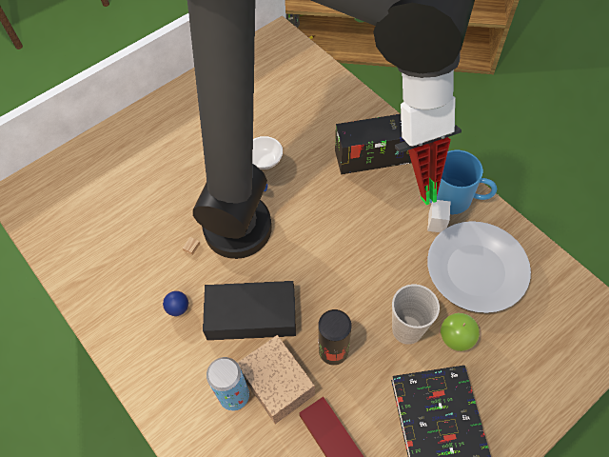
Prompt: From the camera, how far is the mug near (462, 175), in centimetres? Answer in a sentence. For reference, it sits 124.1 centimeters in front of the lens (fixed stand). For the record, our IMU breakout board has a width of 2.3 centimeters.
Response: It's 124.1 centimeters away.

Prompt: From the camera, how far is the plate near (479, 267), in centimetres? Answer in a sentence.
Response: It's 116 centimeters away.

